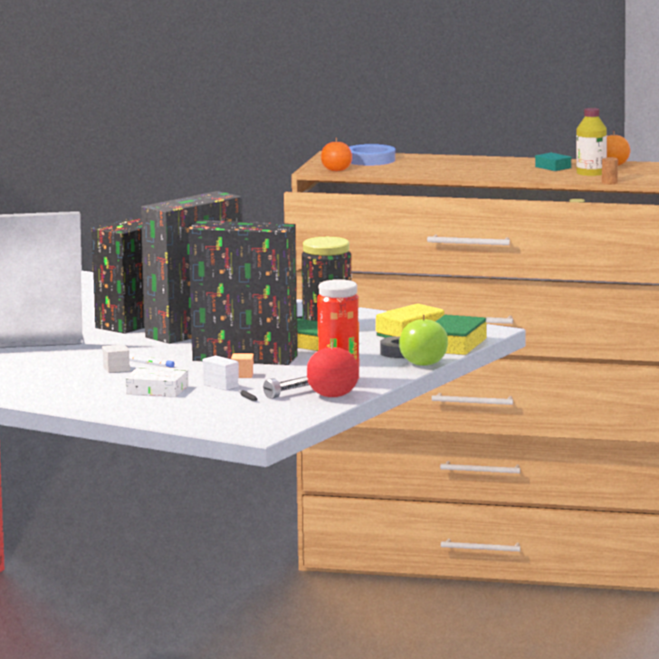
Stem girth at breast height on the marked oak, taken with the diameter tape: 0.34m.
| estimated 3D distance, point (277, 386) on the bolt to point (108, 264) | 0.52m |
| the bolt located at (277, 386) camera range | 5.32m |
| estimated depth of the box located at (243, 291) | 5.51m |
